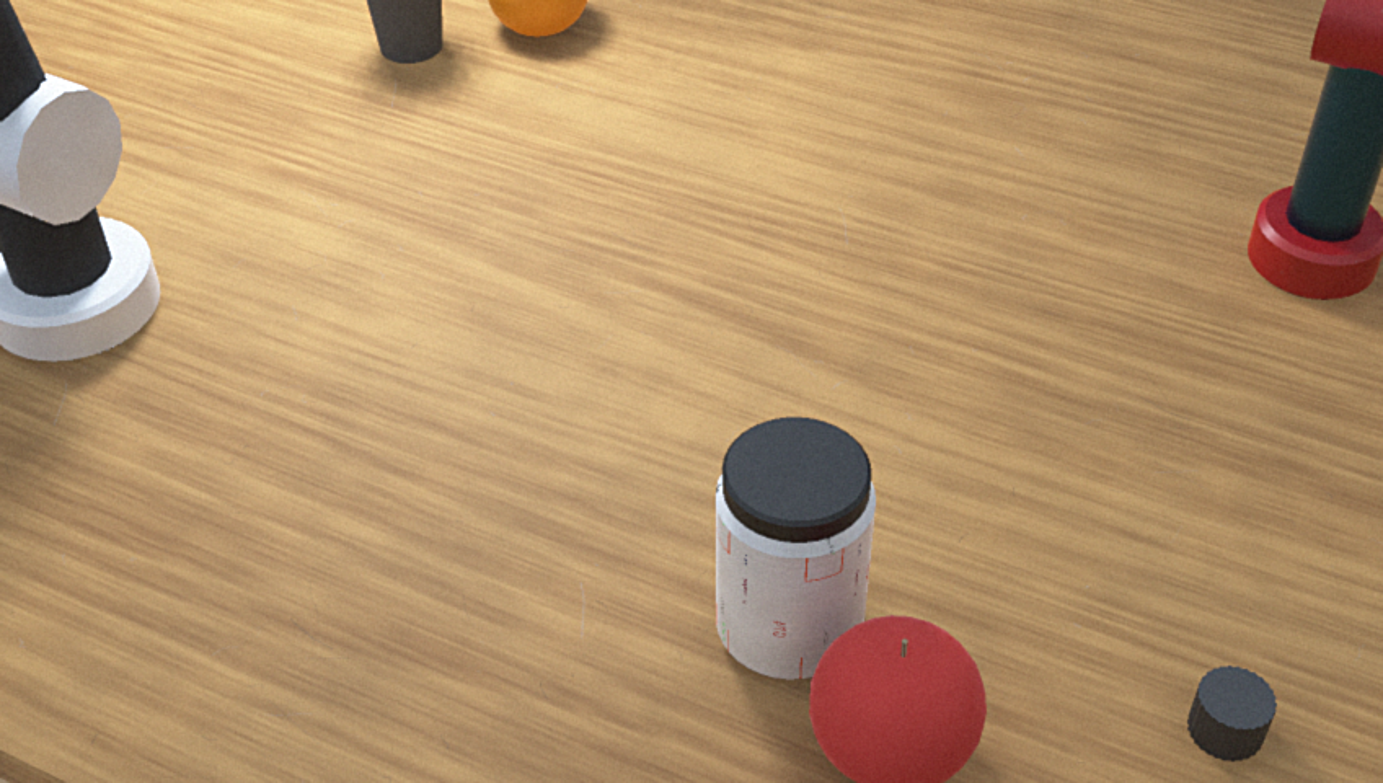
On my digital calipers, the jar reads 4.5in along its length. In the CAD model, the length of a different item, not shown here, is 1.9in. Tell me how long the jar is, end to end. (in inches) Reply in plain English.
4.5in end to end.

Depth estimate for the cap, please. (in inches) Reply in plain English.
That's 27.1in.

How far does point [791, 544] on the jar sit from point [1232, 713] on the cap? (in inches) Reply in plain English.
7.7in

